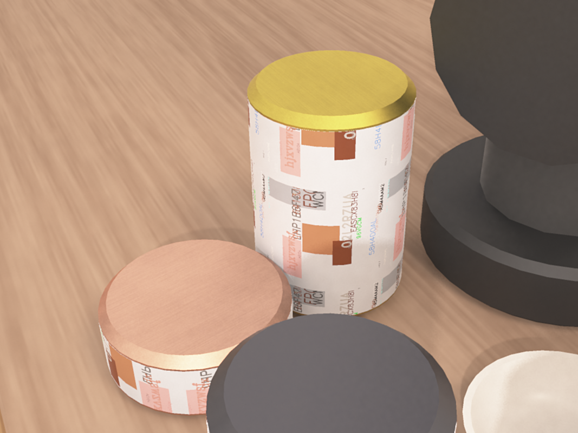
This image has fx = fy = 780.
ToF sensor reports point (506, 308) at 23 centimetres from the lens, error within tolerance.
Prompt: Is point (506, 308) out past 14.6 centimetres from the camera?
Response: yes

